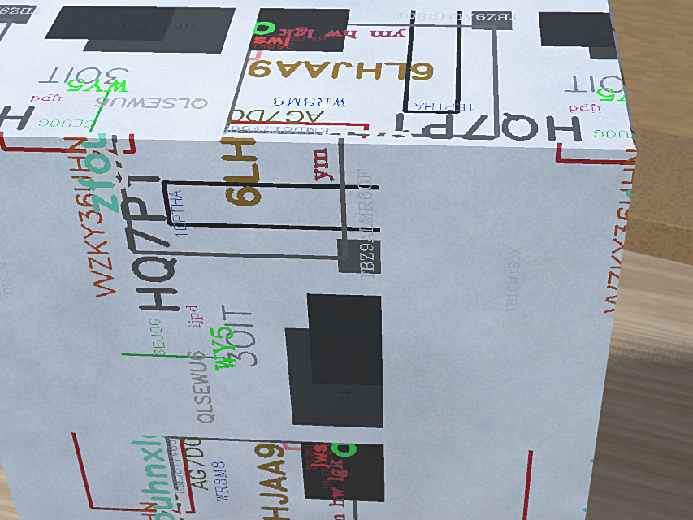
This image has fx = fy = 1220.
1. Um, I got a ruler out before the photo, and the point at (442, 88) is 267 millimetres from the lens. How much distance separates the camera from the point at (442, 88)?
267 millimetres
